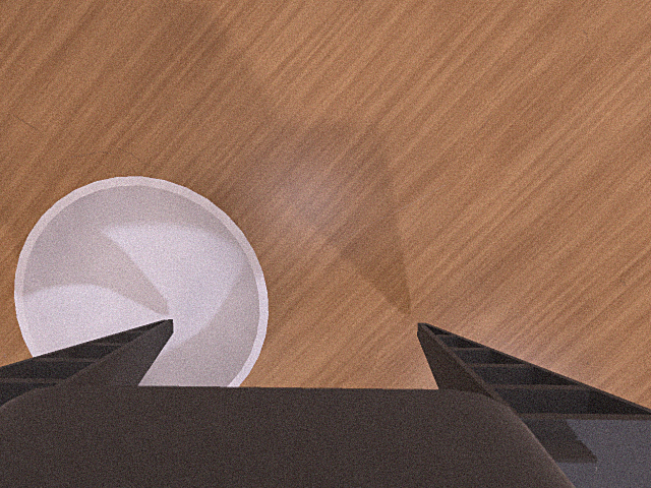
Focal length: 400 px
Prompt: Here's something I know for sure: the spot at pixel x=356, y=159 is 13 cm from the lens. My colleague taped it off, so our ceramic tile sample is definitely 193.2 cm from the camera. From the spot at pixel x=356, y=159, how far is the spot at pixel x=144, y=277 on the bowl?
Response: It comes to 8.1 cm.

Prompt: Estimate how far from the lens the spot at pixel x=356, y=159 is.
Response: From what you told me, 13 cm.

